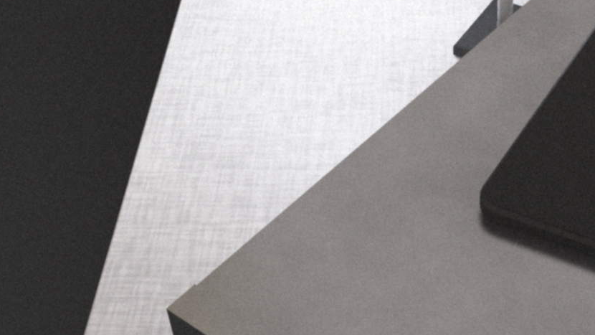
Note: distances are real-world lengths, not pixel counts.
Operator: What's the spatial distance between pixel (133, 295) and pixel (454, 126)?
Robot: About 518 mm, straight-line.
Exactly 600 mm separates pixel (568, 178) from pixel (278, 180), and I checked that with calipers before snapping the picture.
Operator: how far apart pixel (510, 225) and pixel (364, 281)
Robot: It comes to 58 mm.
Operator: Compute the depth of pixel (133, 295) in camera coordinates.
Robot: The camera is 920 mm from pixel (133, 295).
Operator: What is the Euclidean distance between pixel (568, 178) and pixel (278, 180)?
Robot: Based on your figure, 600 mm.
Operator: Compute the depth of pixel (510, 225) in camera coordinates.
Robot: It's 410 mm away.
